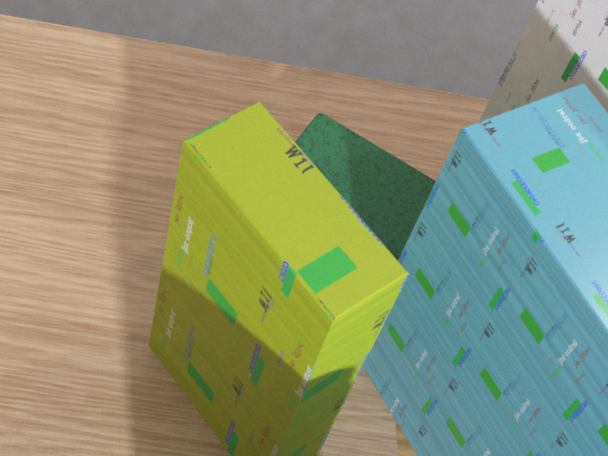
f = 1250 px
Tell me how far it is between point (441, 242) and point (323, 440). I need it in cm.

13.1

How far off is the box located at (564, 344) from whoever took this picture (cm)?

48.1

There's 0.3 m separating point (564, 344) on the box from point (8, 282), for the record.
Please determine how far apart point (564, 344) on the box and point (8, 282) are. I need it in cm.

30

